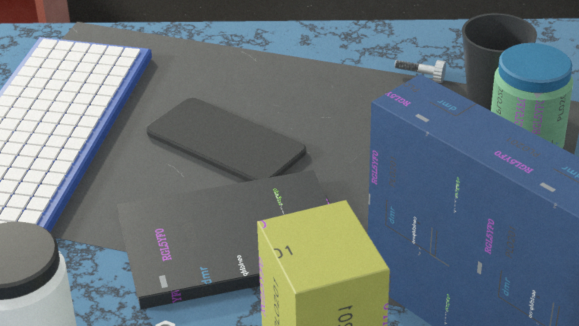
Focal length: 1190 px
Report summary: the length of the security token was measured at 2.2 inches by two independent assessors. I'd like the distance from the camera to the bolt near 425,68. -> The bolt near 425,68 sits about 50.2 inches away.
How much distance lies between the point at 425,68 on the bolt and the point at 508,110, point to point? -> It comes to 6.5 inches.
